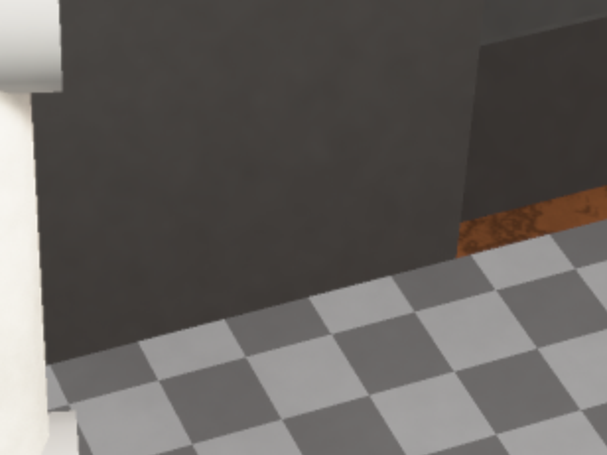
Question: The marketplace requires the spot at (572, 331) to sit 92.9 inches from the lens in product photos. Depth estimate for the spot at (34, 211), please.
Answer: About 43.1 inches.

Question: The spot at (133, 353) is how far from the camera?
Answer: About 56.8 inches.

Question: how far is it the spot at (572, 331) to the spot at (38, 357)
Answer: About 18 inches.

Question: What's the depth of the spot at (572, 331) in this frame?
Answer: About 58 inches.

